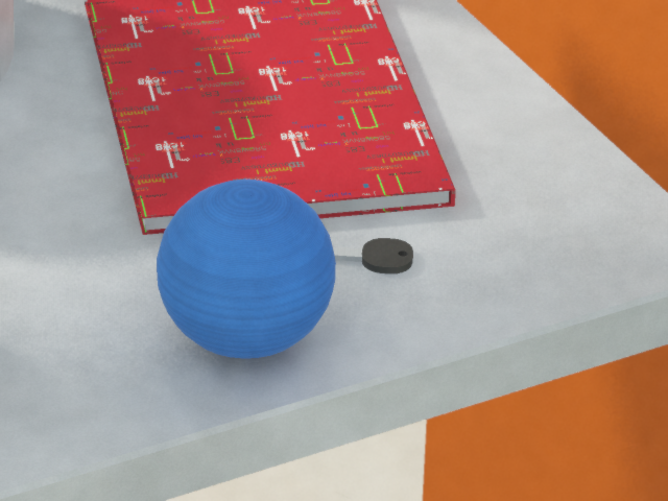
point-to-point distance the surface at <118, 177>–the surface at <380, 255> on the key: 13 centimetres.
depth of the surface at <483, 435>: 229 centimetres.
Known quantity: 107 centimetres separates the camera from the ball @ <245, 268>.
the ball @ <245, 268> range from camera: 107 centimetres.
